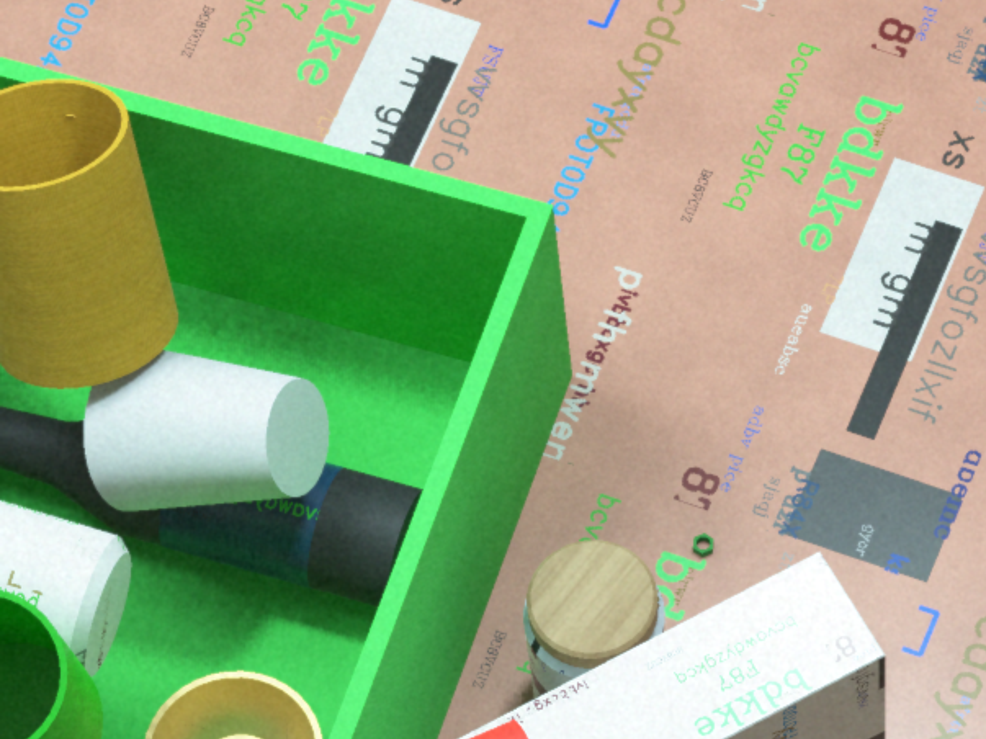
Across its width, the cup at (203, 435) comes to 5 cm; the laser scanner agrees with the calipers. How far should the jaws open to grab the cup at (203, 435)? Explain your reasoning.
True size: about 5.0 cm, as given
There's nothing to calculate: the width is 5.0 cm.
